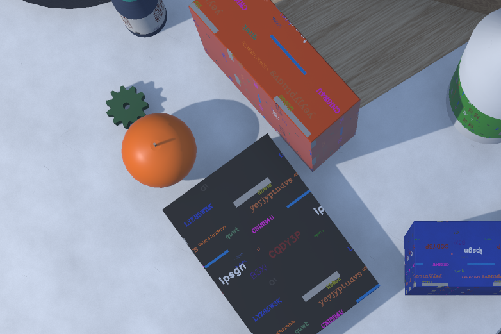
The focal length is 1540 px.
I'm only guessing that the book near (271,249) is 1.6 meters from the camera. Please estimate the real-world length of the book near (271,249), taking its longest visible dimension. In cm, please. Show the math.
Distance from the camera ≈ 150.4 cm
Opposite edges: (214, 171), (327, 325)
Span in the image = √((327 − 214)² + (325 − 171)²) = 191 px
Real span = distance from the camera × span in the image ÷ focal length = 150.4 × 191 ÷ 1540 = 18.7 cm
